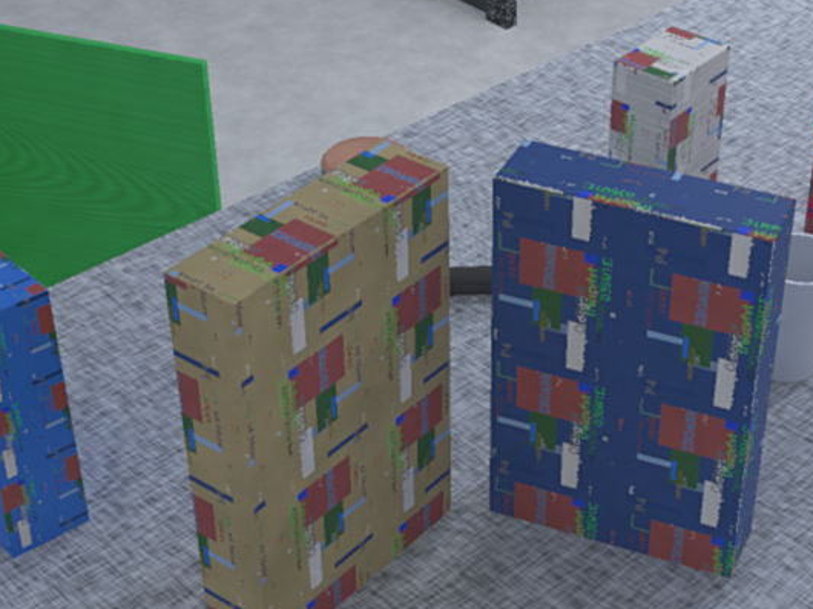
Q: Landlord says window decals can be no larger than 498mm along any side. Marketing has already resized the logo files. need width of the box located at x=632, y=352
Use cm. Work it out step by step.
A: Distance from the camera: about 116.1 cm
Opposite edges: (491, 340), (770, 378)
Size in pixels = sqrt((770 - 491)^2 + (378 - 340)^2) = 282 px
Focal length: about 1740 px
Physical size = distance from the camera * size in pixels / focal length = 116.1 * 282 / 1740 = 18.8 cm
